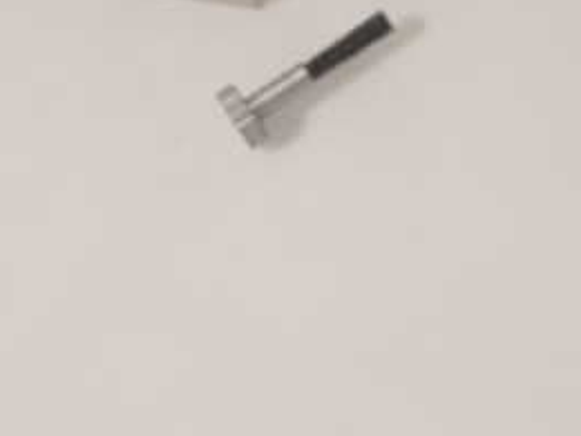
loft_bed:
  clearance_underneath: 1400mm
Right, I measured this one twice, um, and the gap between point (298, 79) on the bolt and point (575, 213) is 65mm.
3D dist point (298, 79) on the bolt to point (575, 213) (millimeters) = 65
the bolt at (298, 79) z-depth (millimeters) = 226
